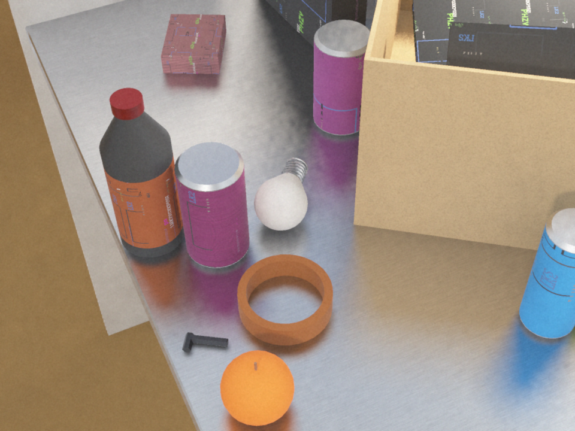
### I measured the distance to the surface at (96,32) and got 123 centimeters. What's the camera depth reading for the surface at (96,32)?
It's 123 centimeters.

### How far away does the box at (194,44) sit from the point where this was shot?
The camera is 116 centimeters from the box at (194,44).

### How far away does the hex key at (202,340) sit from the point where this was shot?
It's 87 centimeters away.

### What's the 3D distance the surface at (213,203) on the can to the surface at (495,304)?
Straight line: 31 centimeters.

